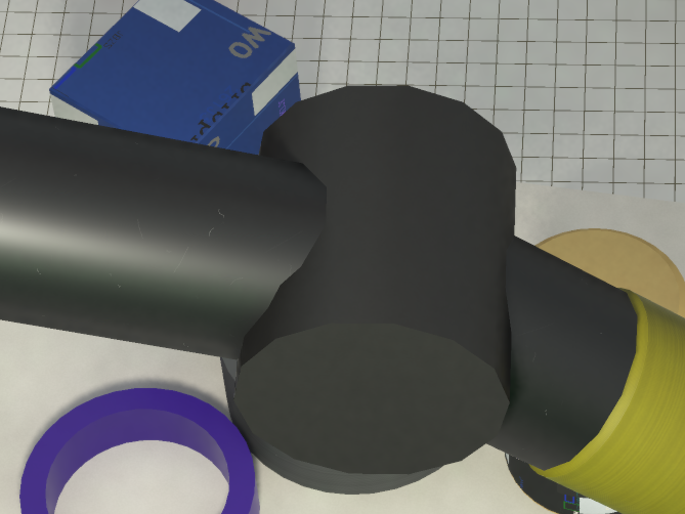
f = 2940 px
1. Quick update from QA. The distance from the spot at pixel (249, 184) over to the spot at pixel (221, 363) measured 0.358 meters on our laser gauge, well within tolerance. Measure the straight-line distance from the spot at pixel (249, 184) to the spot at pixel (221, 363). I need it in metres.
0.358 meters
